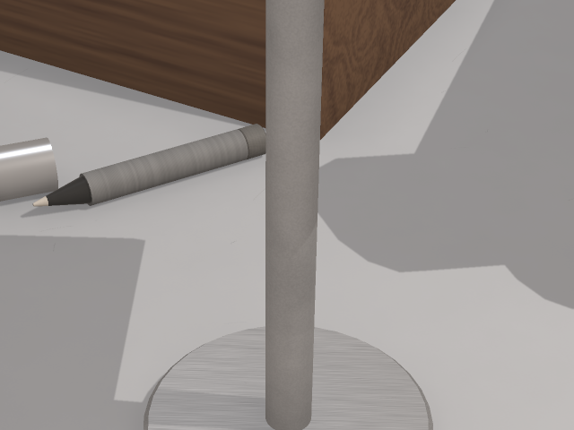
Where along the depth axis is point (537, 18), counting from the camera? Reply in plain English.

Maybe 79.7 cm.

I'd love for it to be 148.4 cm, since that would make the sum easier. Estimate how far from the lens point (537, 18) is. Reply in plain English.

Close to 79.7 cm.

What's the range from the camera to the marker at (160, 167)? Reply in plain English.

Roughly 63.1 cm.

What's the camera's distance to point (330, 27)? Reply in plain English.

The camera is 64.7 cm from point (330, 27).

